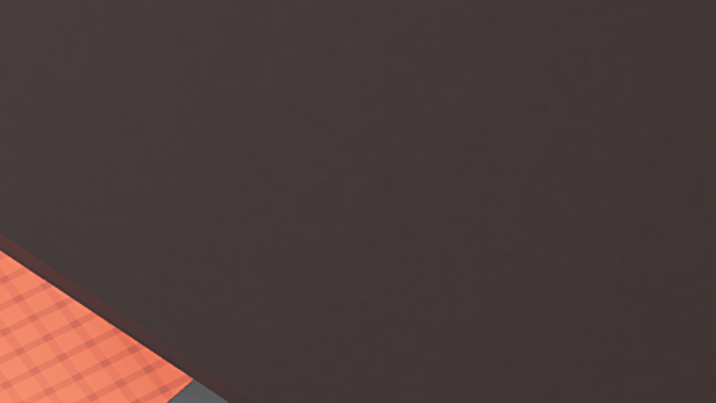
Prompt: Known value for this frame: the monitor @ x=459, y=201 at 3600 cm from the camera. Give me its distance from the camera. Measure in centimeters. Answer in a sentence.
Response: That 3600 cm doesn't fit this picture. I'd estimate 89.7 cm.

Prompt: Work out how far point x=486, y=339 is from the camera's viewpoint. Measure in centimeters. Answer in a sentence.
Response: The camera is 93.2 cm from point x=486, y=339.

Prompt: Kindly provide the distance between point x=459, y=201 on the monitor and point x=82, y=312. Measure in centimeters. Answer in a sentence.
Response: That's roughly 40.1 cm.

